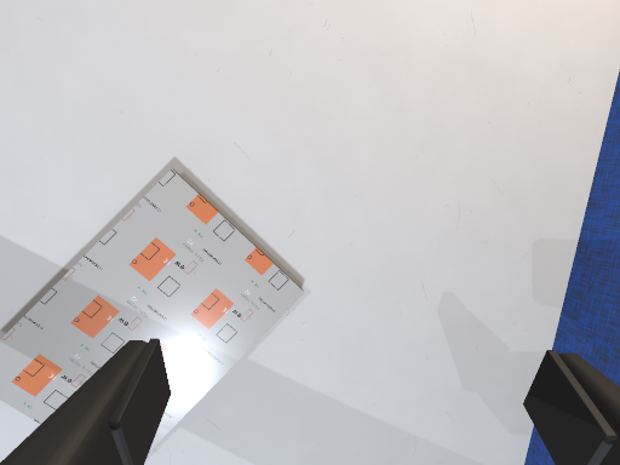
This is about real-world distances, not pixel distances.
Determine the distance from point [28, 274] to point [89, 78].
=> 0.176 m
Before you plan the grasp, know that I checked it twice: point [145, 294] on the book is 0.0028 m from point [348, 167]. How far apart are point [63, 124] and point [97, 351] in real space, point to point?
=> 0.199 m
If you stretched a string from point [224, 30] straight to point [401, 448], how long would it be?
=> 0.488 m
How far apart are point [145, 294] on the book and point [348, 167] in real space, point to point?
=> 0.0028 m can't be right. It looks like about 0.224 m.
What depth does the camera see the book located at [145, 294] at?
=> 0.347 m
